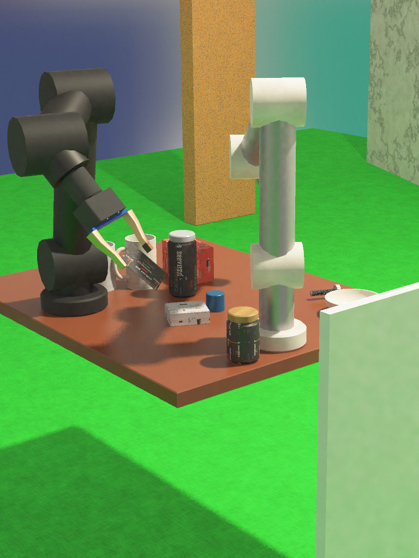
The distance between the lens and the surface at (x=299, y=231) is 5.31 m.
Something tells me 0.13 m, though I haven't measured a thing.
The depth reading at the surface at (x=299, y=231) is 5.31 m.
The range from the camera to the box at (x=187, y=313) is 2.15 m.
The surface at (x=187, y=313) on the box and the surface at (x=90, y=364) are 1.57 m apart.
